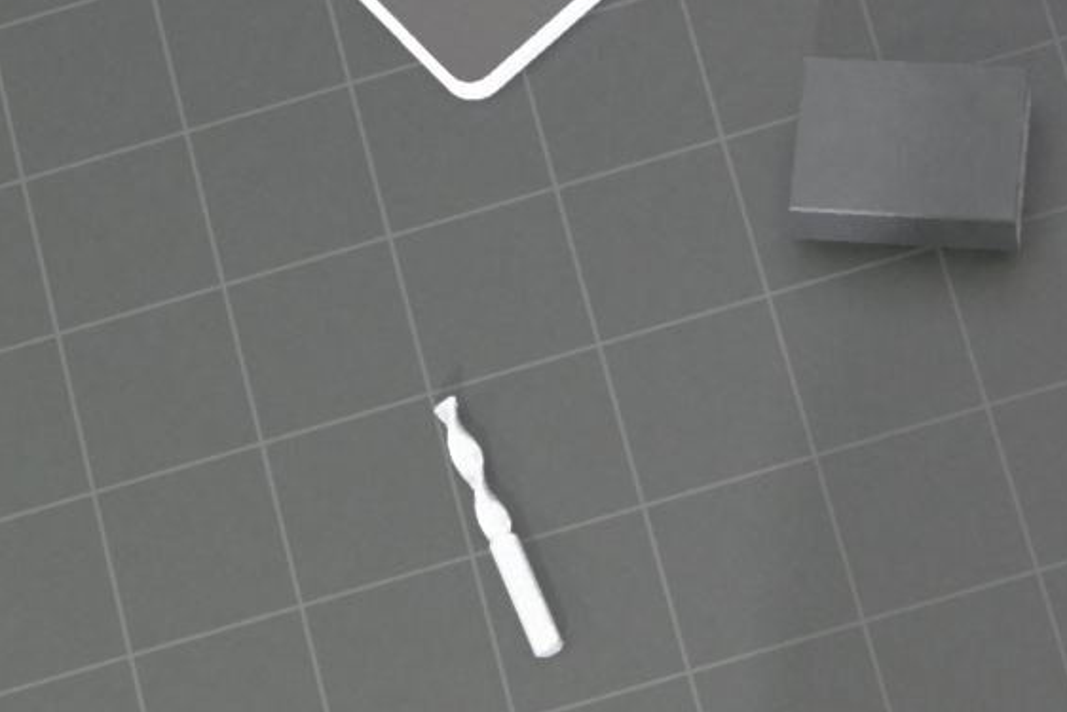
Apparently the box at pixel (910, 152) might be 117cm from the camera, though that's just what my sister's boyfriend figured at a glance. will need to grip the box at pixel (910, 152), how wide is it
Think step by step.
Depth: about 92.9 cm
Edge pixels: (796, 146), (1023, 159)
Apparent span = sqrt((1023 - 796)^2 + (159 - 146)^2) = 227 px
Focal length: about 3300 px
Actual span = depth * apparent span / focal length = 92.9 * 227 / 3300 = 6.4 cm
